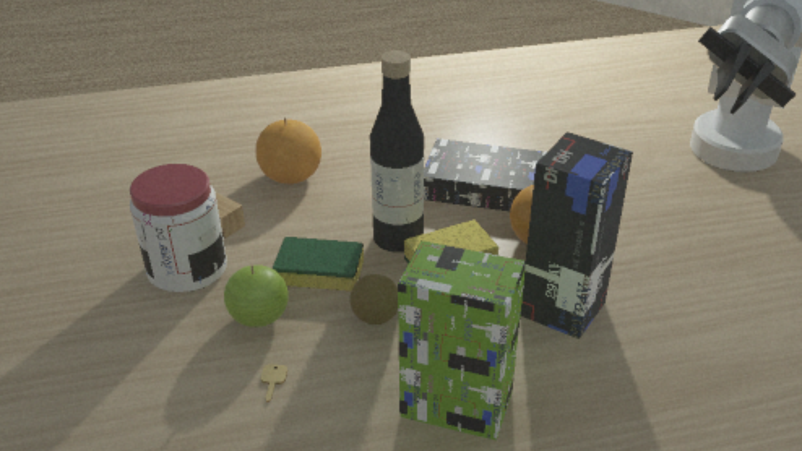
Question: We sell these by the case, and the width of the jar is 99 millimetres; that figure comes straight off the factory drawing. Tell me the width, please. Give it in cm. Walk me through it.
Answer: Physical span: about 9.9 cm, as given
No estimate is needed, so the answer is 9.9 cm.
